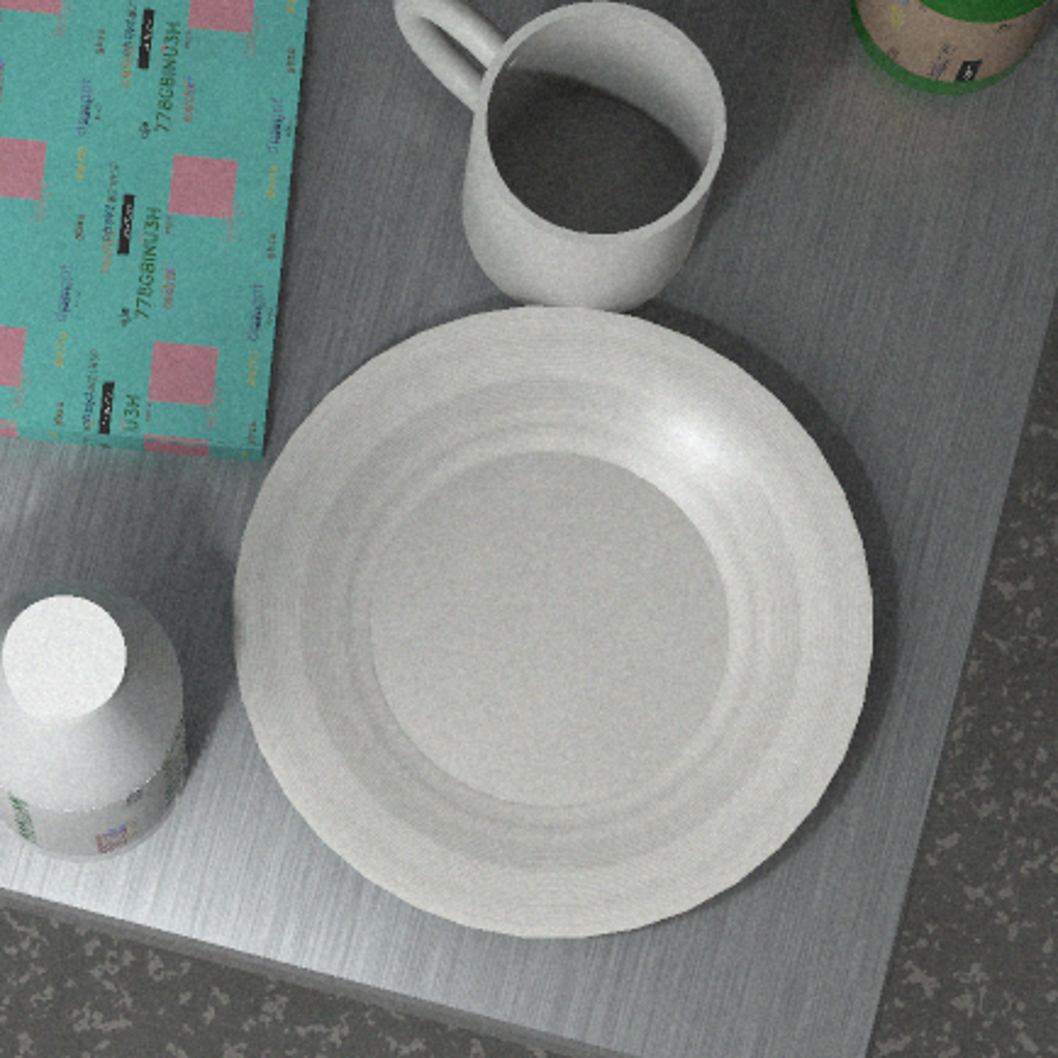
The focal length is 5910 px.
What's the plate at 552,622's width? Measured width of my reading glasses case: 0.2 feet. 0.6 feet.
